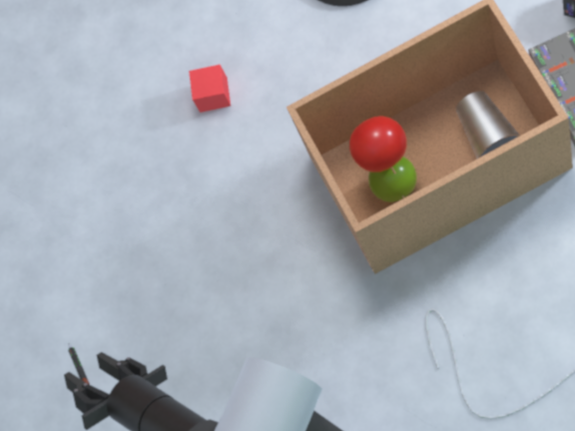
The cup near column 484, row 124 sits 2.23 meters from the camera.
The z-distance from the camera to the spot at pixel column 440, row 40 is 2.2 meters.
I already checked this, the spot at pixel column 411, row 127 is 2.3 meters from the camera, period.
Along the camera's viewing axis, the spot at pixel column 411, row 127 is 2.3 meters out.
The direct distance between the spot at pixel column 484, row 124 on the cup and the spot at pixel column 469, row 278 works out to 0.2 meters.
